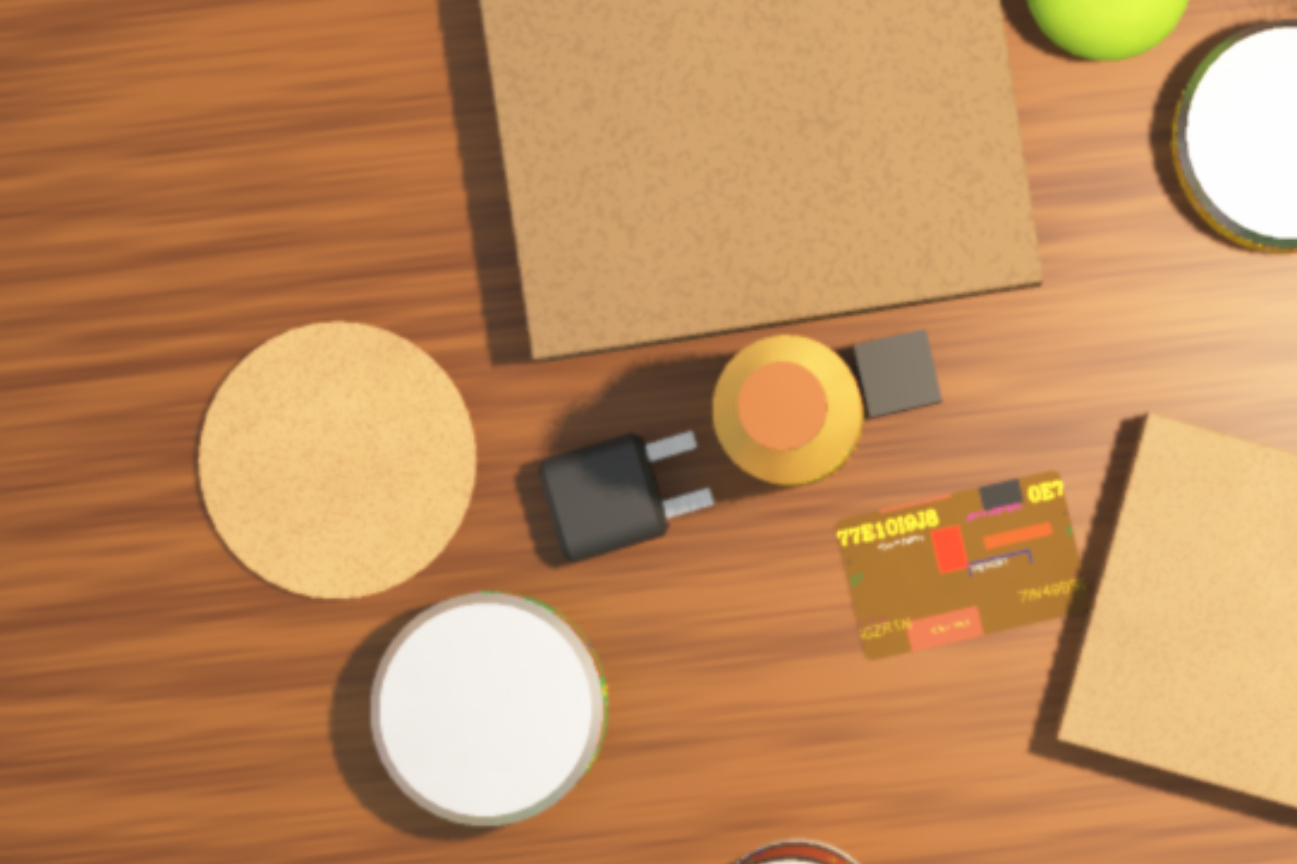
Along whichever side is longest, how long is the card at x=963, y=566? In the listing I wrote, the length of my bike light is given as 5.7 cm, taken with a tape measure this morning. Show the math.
Depth ≈ 152.6 cm
Opposite edges: (852, 590), (1072, 540)
Apparent span = √((1072 − 852)² + (590 − 540)²) = 226 px
Focal length ≈ 4090 px
Real span = depth × apparent span / focal length = 152.6 × 226 / 4090 = 8.4 cm
